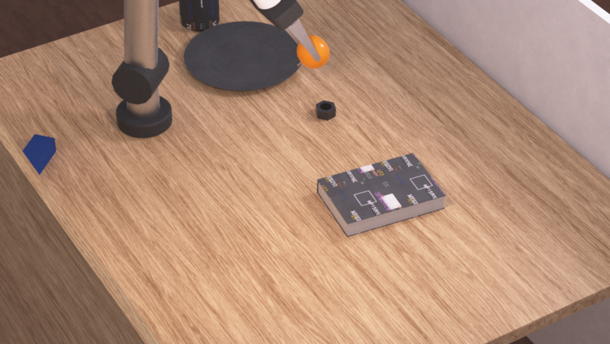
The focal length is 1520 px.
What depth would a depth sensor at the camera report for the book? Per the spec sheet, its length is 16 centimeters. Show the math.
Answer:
True size = 16.0 cm, as given
Edges: (328, 209), (432, 178)
Size in the image = sqrt((432 - 328)^2 + (209 - 178)^2) = 109 px
Depth = focal length * true size / size in the image = 1520 * 16.0 / 109 = 223.1 cm
